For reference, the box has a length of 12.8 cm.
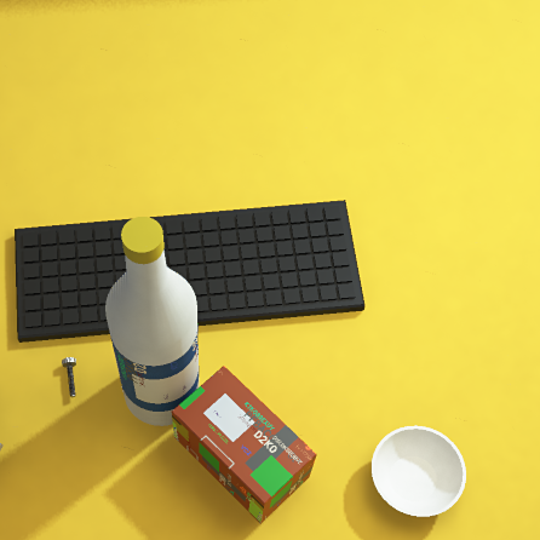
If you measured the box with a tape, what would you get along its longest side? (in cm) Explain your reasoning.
True span ≈ 12.8 cm (given)
There's nothing to calculate: the length is 12.8 cm.
